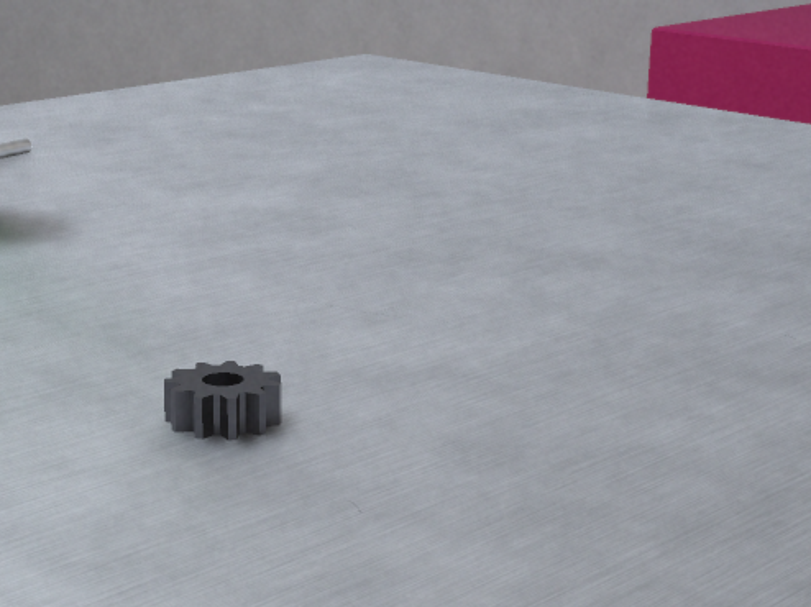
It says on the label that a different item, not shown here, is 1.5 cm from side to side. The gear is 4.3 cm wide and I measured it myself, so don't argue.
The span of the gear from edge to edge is 4.3 cm.
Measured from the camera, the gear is 64.7 cm away.
